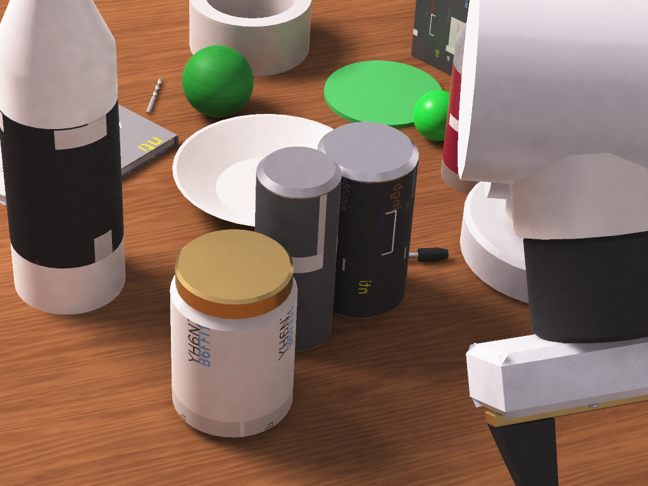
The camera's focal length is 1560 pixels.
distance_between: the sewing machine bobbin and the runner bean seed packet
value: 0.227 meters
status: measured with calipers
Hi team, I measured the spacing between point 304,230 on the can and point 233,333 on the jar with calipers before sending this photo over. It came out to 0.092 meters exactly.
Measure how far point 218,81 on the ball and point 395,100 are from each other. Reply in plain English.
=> 0.154 meters
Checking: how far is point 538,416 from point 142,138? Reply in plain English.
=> I get 0.543 meters.
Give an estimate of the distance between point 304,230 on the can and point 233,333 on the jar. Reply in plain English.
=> Using the given value, 0.092 meters.
